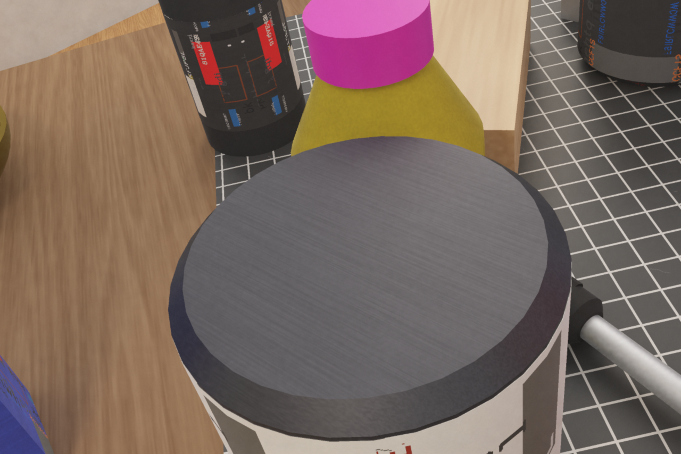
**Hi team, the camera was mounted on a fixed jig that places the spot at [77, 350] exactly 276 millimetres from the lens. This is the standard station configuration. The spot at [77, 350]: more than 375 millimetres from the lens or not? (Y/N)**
N

